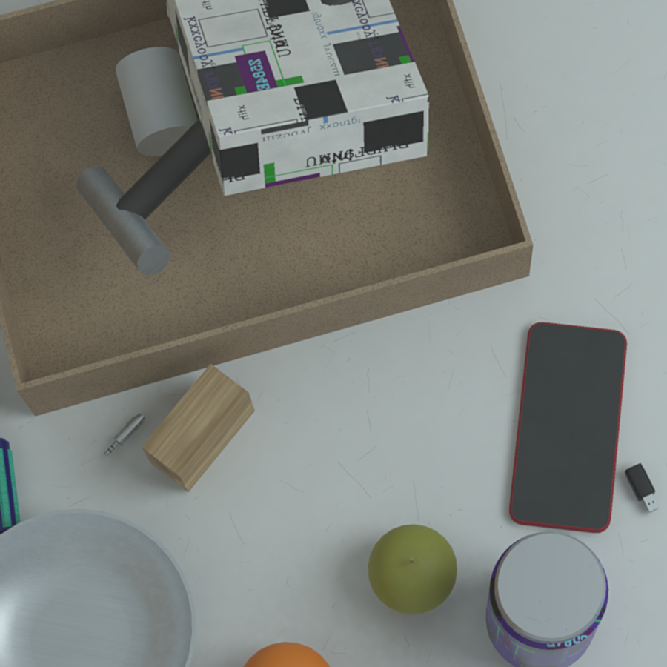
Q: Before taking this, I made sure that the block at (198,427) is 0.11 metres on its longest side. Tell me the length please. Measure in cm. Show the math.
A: Actual span ≈ 11.0 cm (your figure)
There's nothing to calculate: the length is 11.0 cm.
